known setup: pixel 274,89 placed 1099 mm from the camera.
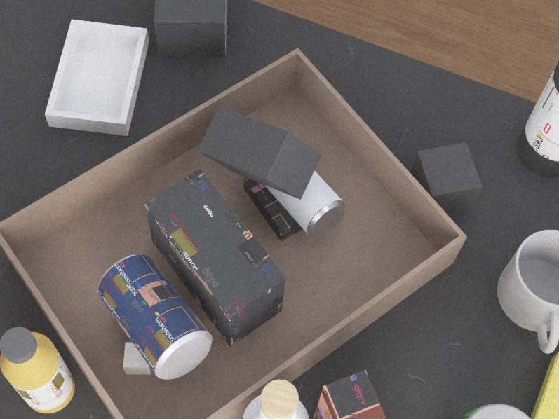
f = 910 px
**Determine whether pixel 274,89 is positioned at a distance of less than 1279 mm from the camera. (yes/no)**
Yes

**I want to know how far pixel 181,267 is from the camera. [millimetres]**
Around 967 mm

